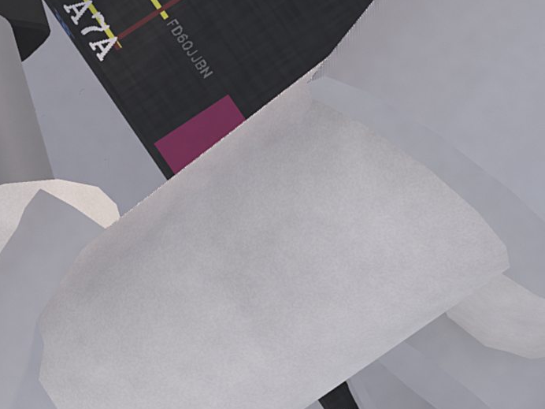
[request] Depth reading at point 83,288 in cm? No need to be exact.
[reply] 78
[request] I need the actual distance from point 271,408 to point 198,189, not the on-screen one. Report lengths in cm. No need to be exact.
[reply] 7
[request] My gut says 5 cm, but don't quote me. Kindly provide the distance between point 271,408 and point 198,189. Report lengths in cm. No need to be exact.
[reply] 7
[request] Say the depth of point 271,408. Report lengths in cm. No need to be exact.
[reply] 77
